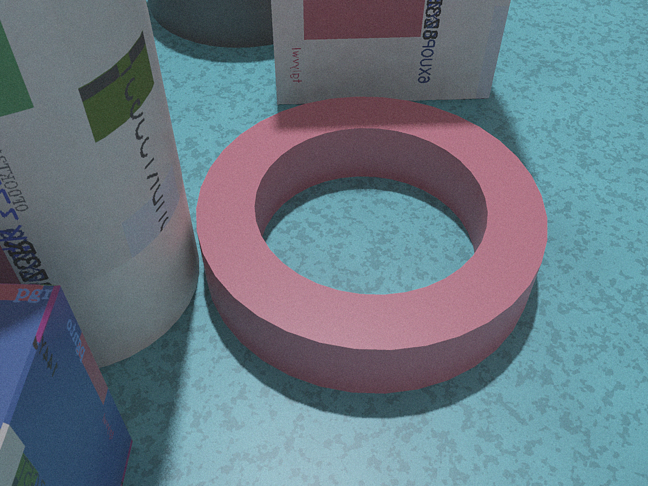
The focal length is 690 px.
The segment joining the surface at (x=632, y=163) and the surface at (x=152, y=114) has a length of 19.4 centimetres.
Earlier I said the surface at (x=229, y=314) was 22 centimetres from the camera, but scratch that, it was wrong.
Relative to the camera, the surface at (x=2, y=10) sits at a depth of 12.6 centimetres.
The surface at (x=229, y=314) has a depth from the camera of 21.2 centimetres.
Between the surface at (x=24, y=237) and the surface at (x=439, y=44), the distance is 18.3 centimetres.
